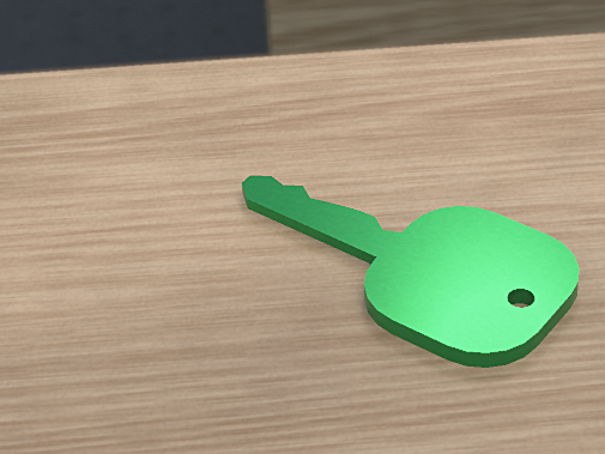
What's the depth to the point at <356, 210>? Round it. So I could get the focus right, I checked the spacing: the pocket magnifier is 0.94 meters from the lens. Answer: 0.3 meters
